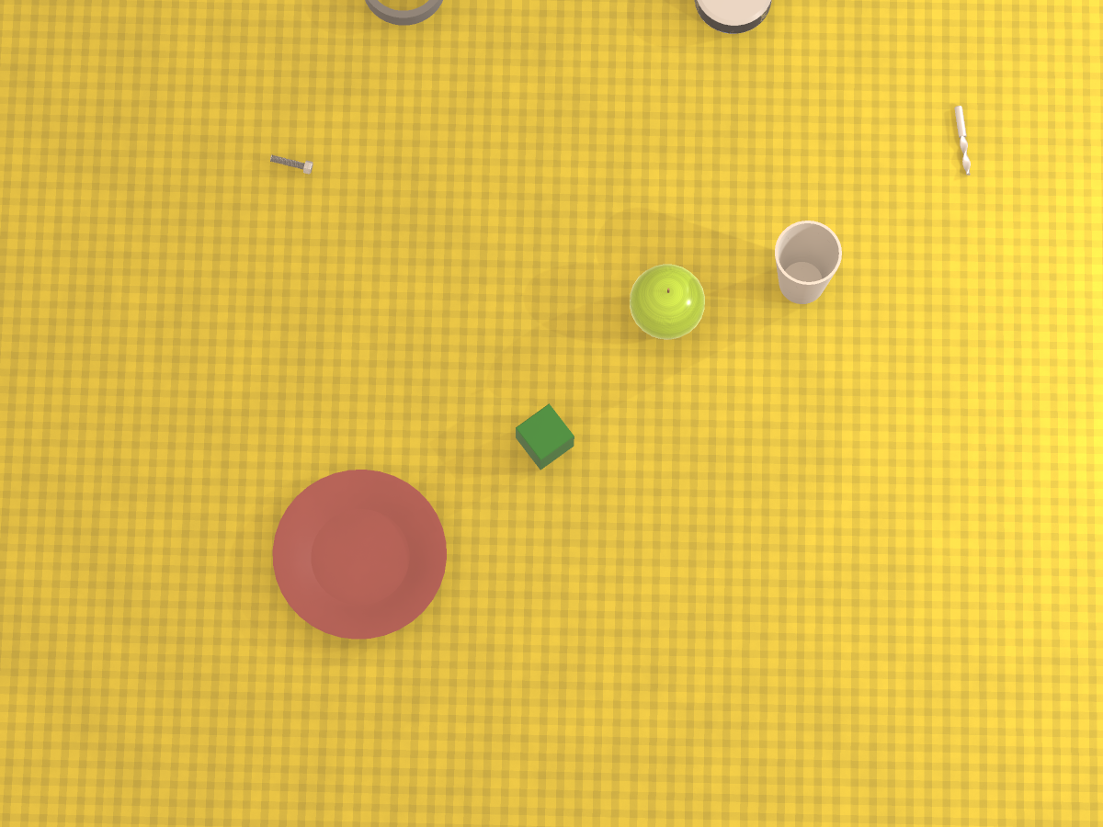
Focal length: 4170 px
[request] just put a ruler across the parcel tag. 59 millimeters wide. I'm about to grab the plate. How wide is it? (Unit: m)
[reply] 0.18 m
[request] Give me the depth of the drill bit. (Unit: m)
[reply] 4.53 m
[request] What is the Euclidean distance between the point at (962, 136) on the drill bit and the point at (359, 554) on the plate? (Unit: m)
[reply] 0.8 m
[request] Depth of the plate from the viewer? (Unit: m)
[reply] 4.41 m
